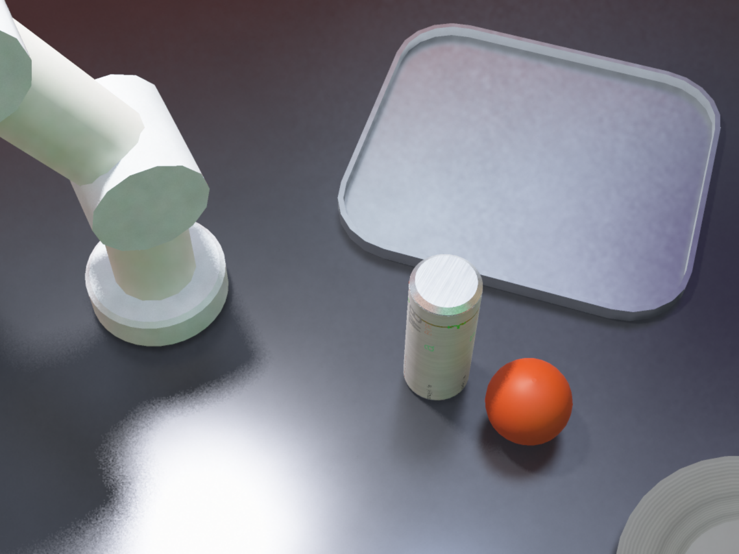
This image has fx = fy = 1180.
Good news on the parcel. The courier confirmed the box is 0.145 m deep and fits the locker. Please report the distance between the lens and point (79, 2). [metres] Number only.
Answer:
1.19
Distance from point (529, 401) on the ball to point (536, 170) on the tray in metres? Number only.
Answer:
0.279
